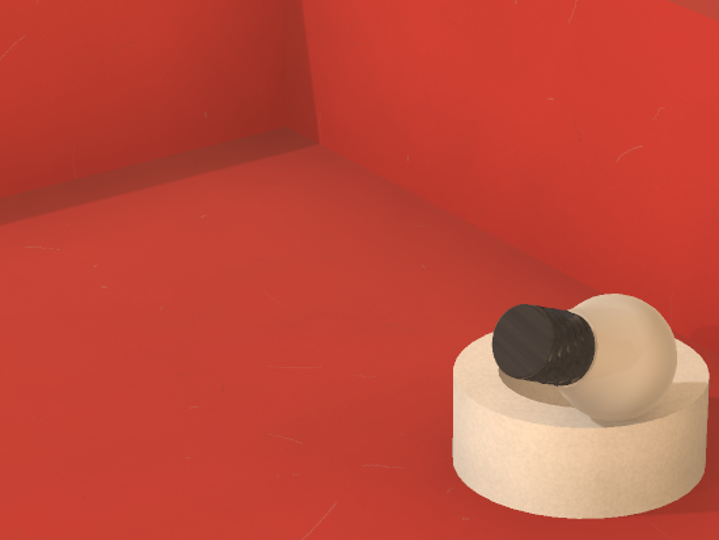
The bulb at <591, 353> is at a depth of 578 mm.
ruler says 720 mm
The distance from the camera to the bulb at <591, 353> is 720 mm.
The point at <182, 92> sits 959 mm from the camera.
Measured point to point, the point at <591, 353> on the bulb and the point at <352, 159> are 250 mm apart.
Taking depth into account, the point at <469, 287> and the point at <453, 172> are 54 mm apart.
